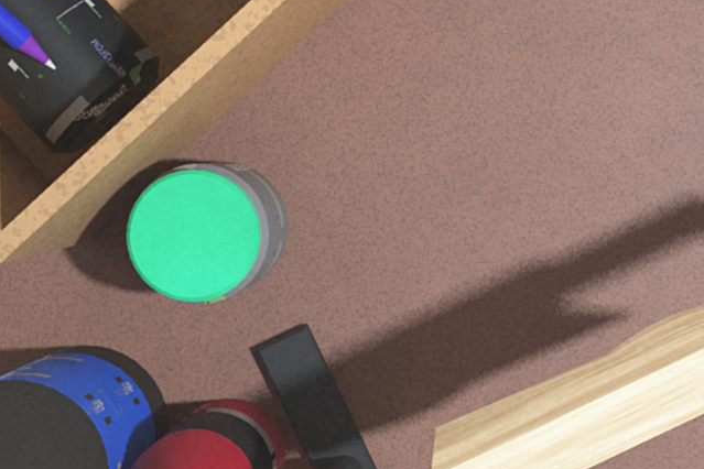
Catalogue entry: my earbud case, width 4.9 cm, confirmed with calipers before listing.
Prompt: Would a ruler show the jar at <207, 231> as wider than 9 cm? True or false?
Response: false

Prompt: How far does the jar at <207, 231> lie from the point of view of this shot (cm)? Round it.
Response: approx. 99 cm

